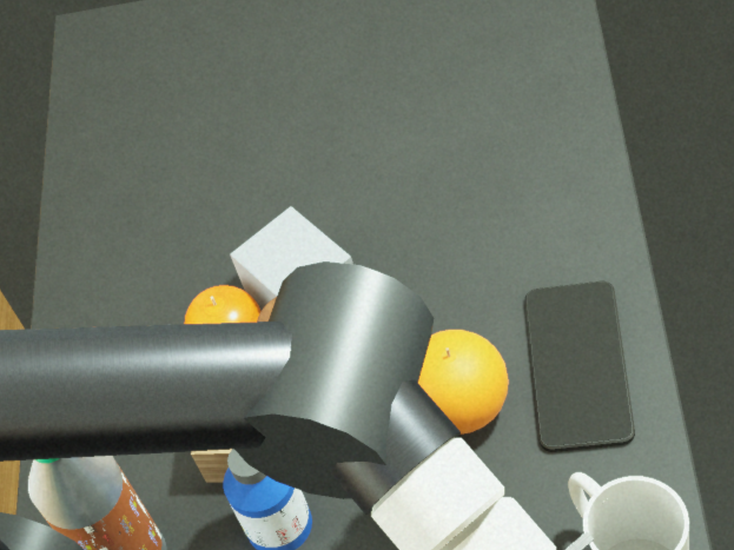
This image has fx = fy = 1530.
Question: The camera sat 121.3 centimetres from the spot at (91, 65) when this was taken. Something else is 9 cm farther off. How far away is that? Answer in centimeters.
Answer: 130.3 cm.

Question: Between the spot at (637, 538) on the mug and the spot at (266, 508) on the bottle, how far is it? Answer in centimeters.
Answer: 21.8 cm.

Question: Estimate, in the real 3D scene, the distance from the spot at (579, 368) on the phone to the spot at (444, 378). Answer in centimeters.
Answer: 10 cm.

